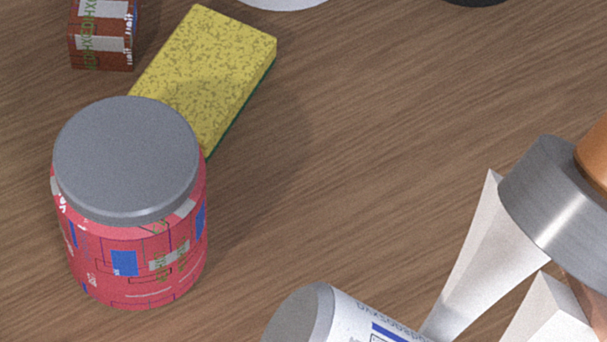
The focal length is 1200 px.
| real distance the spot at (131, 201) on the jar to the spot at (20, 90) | 21.6cm |
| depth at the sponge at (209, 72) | 80.8cm |
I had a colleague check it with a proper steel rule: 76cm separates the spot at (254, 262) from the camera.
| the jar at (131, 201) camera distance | 64.7cm |
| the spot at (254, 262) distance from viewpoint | 76cm |
